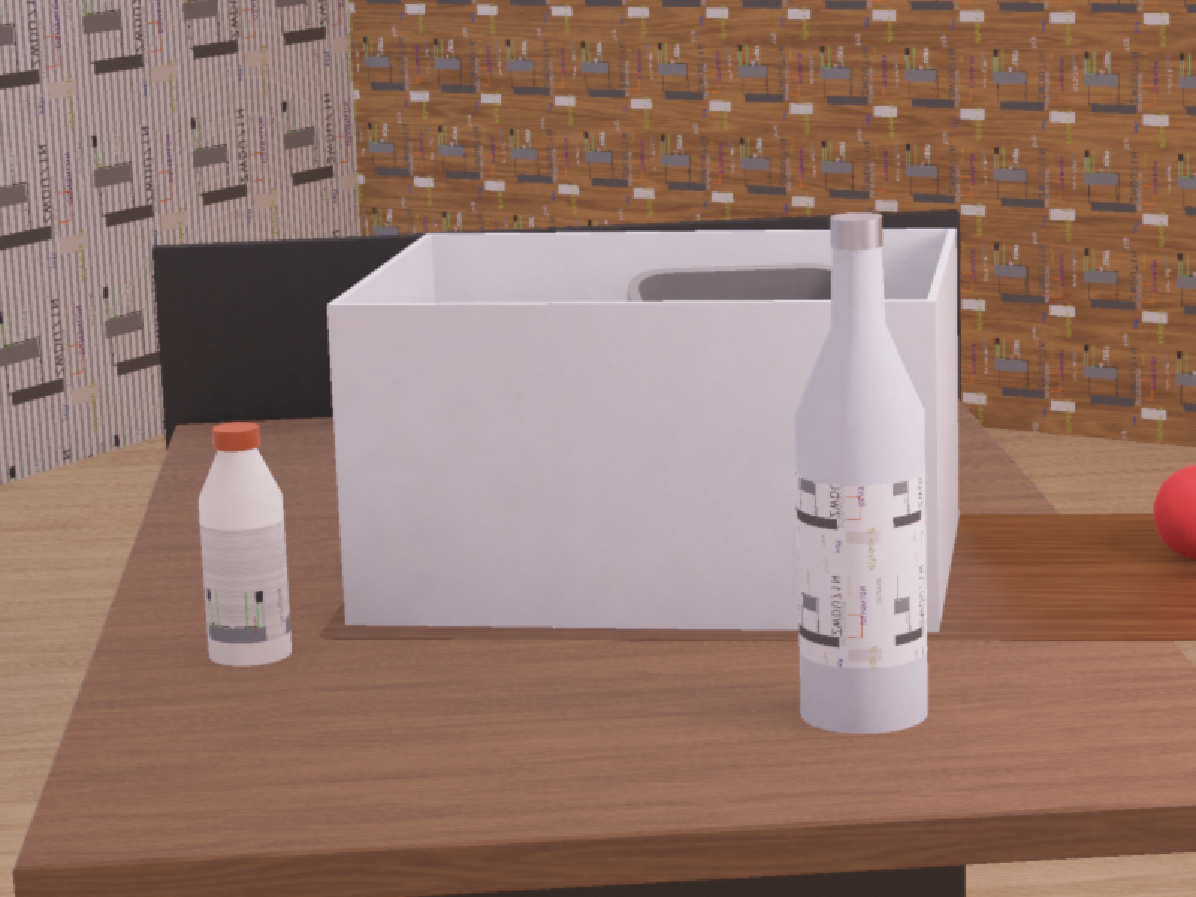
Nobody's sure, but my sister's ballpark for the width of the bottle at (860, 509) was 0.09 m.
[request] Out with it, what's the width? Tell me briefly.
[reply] Roughly 0.07 m.
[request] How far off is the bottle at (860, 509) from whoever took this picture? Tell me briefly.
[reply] That's 1.69 m.
